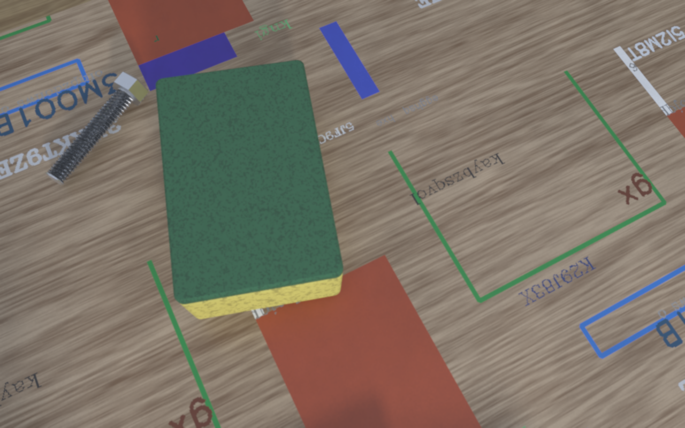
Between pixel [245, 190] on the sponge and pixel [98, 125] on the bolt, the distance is 0.1m.
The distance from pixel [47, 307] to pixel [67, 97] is 0.11m.
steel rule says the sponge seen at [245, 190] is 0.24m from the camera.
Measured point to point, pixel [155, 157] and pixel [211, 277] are 0.09m apart.
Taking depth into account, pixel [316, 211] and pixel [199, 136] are 0.06m apart.
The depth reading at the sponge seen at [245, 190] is 0.24m.
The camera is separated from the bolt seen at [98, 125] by 0.28m.
